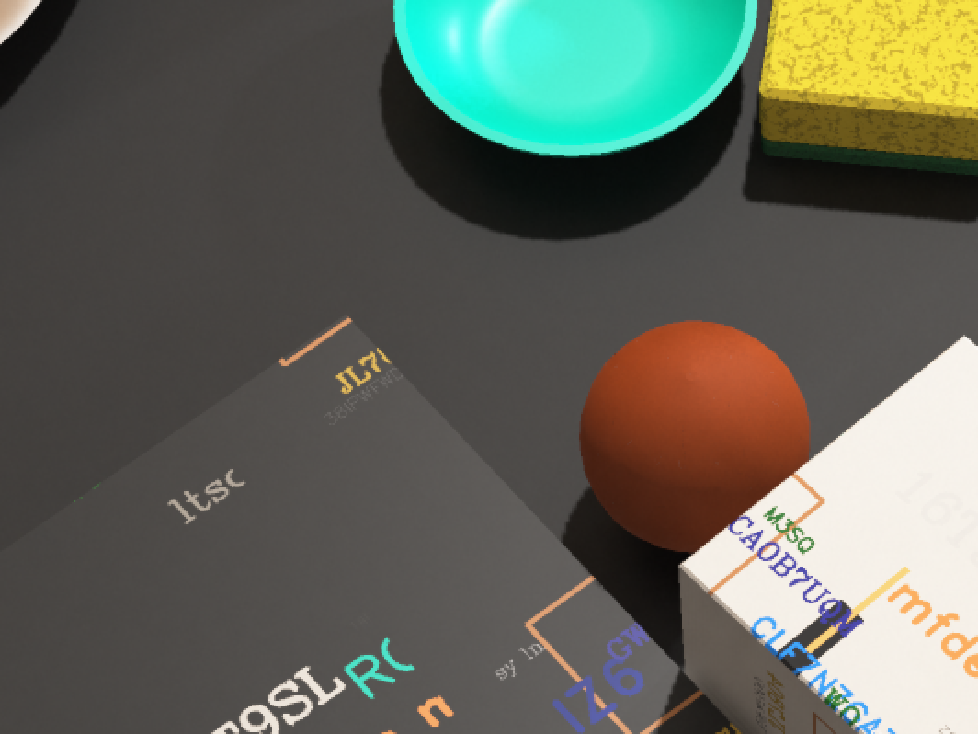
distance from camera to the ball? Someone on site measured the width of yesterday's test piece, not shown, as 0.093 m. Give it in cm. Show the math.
Real span ≈ 5.6 cm
Endpoints: (597, 499), (776, 355)
Apparent span = √((776 - 597)² + (499 - 355)²) = 230 px
Focal length ≈ 5600 px
Distance = focal length × real span / apparent span = 5600 × 5.6 / 230 = 136.3 cm
